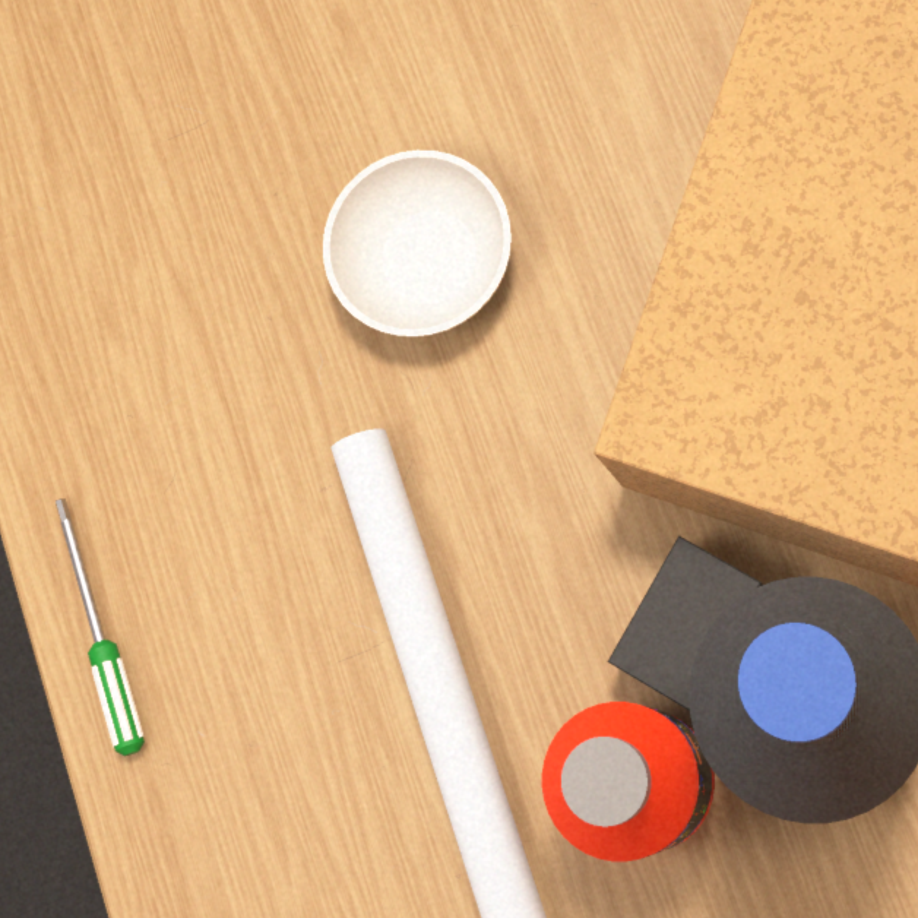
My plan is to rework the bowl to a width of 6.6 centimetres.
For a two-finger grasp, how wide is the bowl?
8.1 centimetres
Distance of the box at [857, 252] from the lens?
74.1 centimetres
